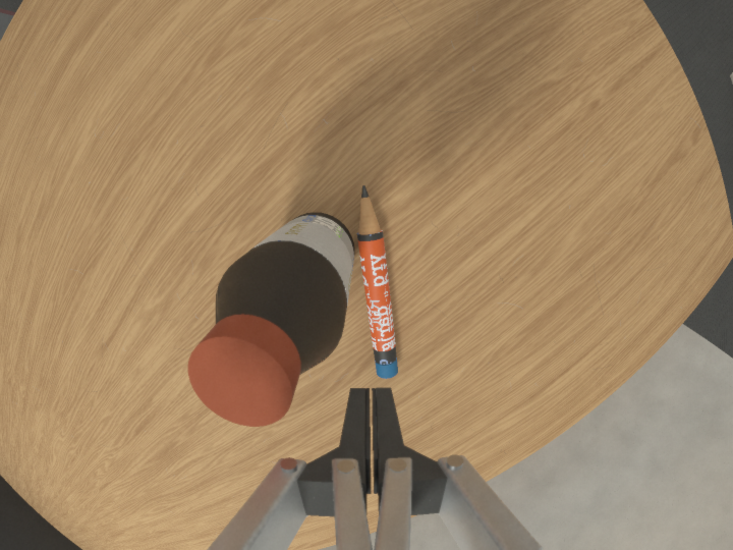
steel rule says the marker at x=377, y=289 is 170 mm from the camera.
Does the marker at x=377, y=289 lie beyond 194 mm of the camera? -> No.
